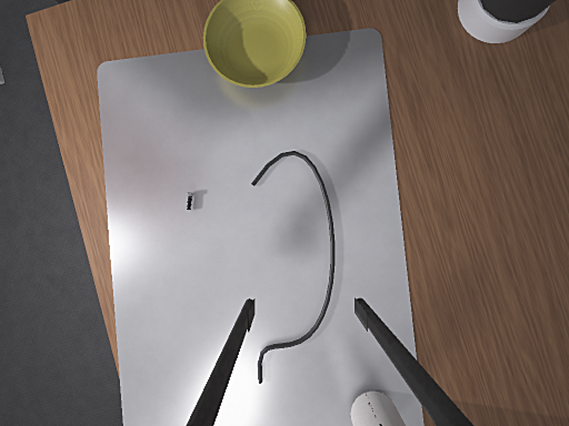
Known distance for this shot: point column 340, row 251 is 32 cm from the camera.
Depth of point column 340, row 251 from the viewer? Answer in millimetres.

320 mm

